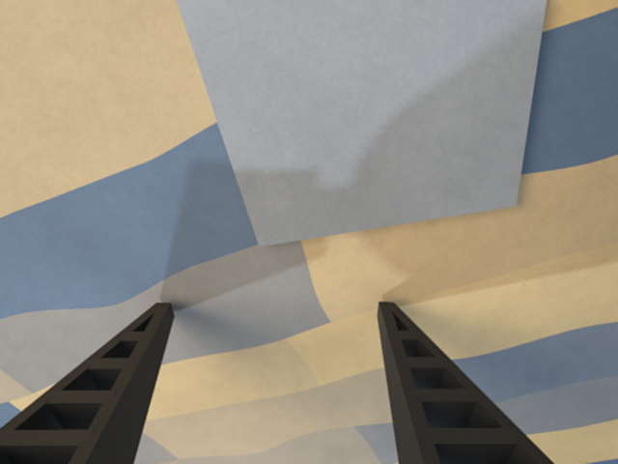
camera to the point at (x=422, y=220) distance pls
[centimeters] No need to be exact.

10 centimetres

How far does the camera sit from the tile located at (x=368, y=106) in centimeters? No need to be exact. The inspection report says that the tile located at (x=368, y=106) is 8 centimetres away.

8 centimetres

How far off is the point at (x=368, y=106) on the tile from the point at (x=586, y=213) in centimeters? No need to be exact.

6 centimetres

